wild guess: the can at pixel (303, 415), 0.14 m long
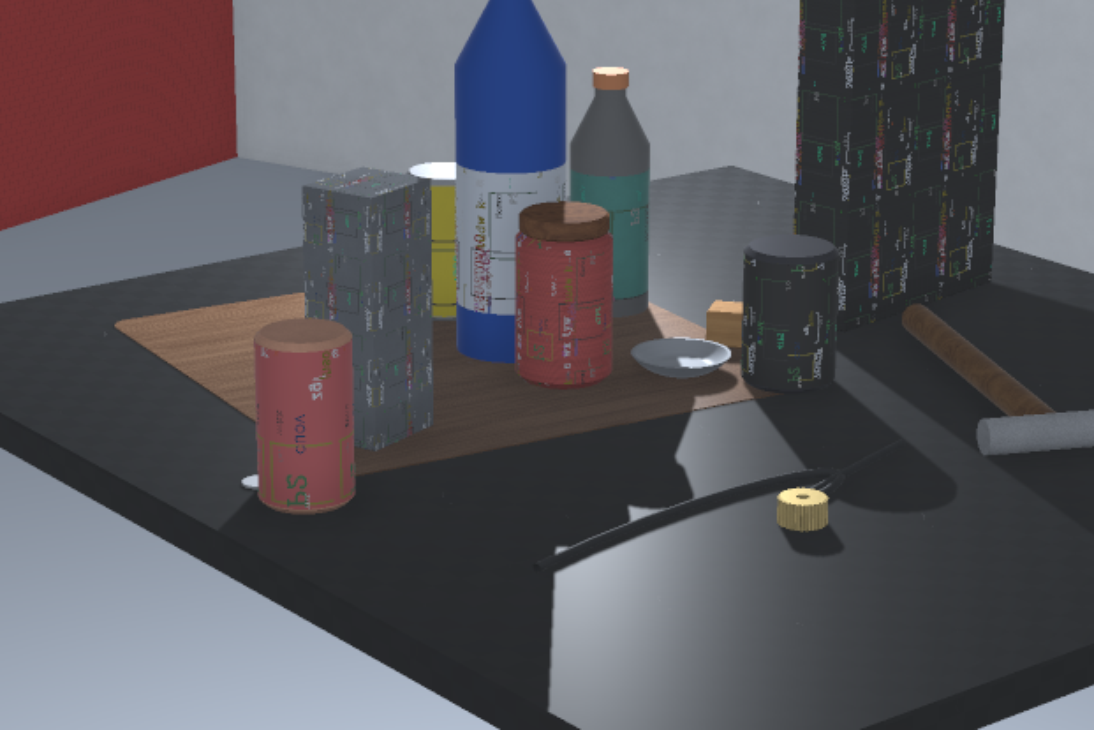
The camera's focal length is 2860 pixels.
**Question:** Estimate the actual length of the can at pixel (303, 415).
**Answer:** 0.13 m.

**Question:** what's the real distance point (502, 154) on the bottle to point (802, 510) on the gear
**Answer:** 0.45 m.

